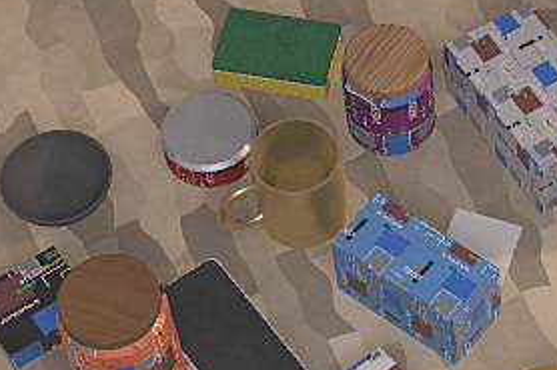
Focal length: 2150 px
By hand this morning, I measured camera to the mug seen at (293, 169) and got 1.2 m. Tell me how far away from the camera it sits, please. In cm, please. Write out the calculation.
Depth = 120.0 cm (from the question)
Answer: 120.0 cm
